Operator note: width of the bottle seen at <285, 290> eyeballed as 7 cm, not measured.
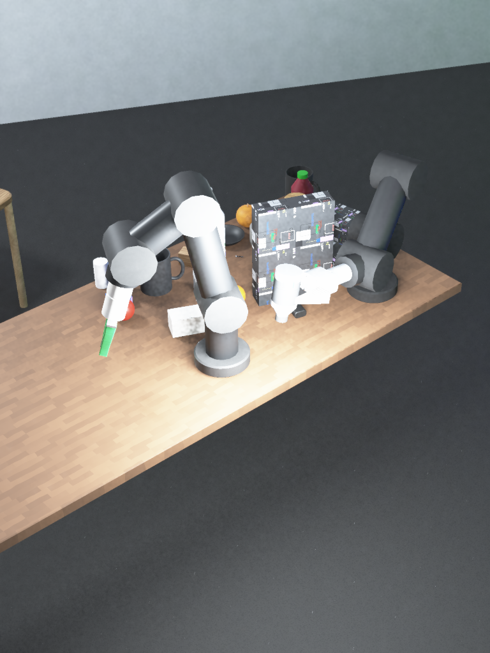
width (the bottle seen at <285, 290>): 6 cm.
